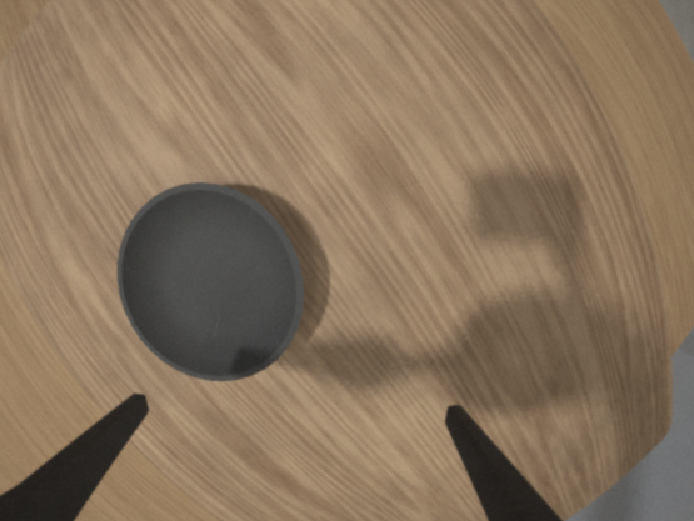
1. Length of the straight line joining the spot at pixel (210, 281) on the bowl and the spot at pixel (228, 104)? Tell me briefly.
Close to 3.2 inches.
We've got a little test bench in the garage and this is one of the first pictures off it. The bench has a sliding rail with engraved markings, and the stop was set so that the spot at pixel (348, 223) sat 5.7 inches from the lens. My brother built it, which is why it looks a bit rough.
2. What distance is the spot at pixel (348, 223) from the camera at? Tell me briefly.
From what you told me, 5.7 inches.
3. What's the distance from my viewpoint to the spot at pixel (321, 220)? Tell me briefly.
The camera is 5.7 inches from the spot at pixel (321, 220).
